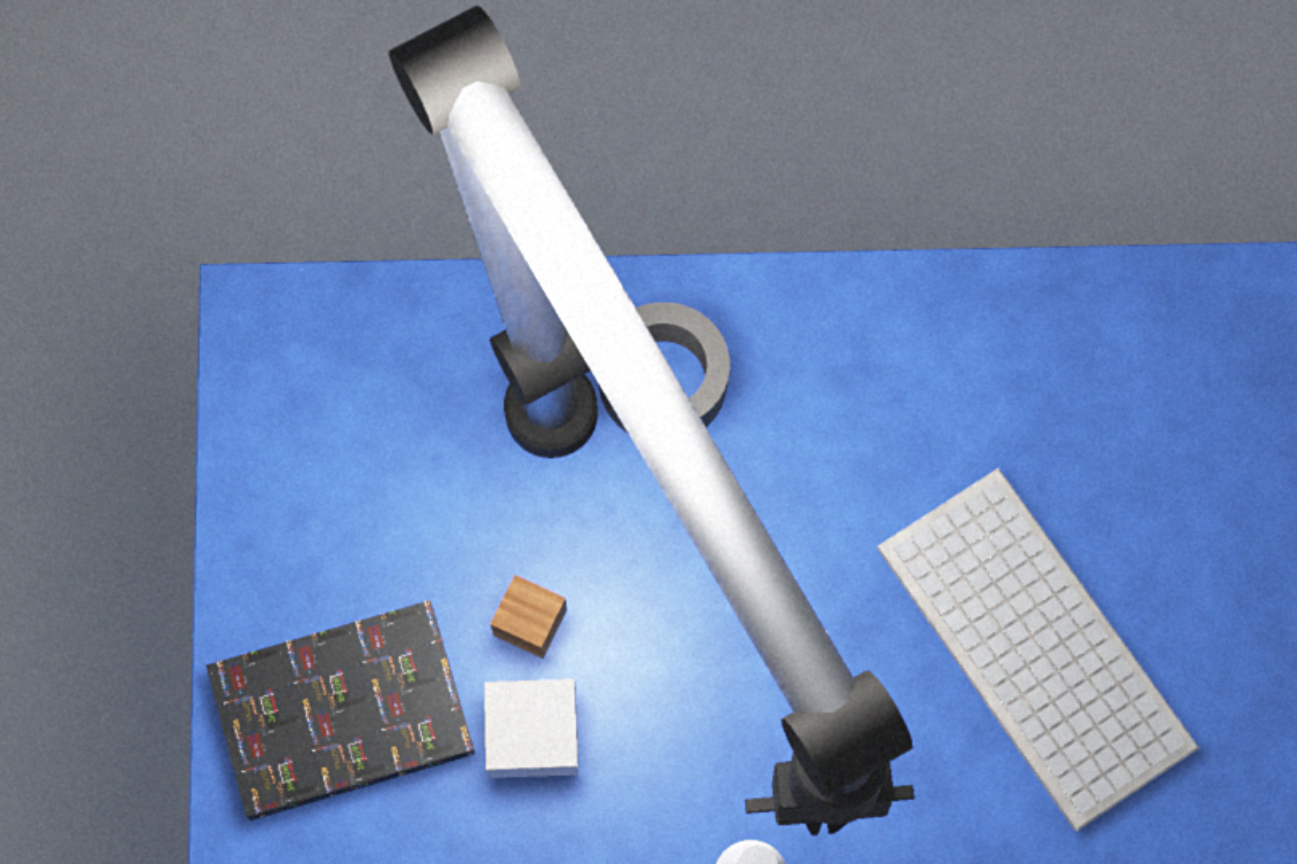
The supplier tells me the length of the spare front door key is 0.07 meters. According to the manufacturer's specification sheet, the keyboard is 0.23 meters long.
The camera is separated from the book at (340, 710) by 1.5 meters.
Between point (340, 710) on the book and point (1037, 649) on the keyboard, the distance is 0.47 meters.
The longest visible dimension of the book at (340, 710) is 0.15 meters.
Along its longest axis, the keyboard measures 0.23 meters.
